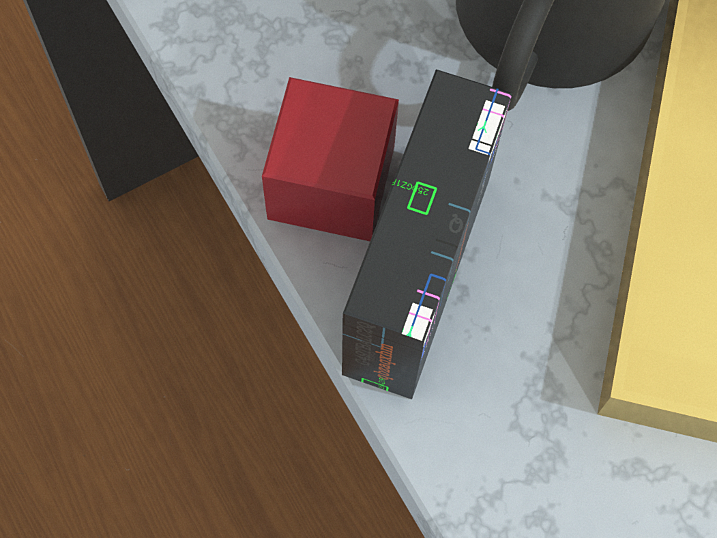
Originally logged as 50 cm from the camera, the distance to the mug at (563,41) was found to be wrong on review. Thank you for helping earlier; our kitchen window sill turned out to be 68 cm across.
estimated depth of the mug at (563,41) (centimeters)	49
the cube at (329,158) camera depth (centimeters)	46.4
